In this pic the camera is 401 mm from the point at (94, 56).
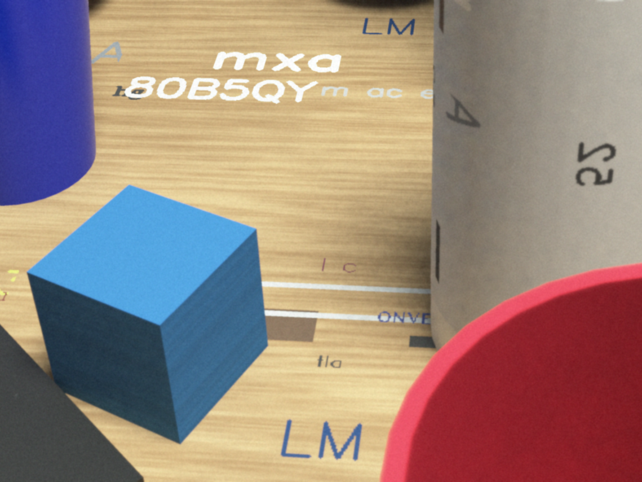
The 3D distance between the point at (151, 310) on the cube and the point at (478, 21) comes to 87 mm.
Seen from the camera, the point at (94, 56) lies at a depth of 401 mm.
